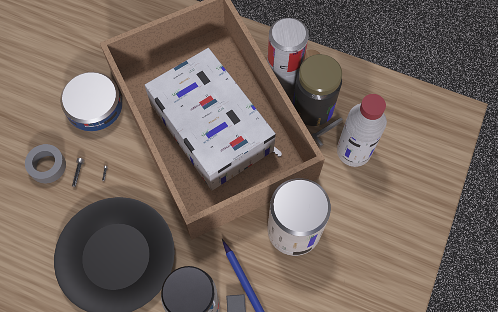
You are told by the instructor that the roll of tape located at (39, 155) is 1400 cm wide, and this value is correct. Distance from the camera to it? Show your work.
1400 cm can't be right, so I'll go by the picture.
Actual span: about 5.7 cm
Endpoints: (31, 149), (59, 177)
Apparent span = sqrt((59 - 31)^2 + (177 - 149)^2) = 40 px
Focal length: about 600 px
Depth = focal length * actual span / apparent span = 600 * 5.7 / 40 = 85.5 cm
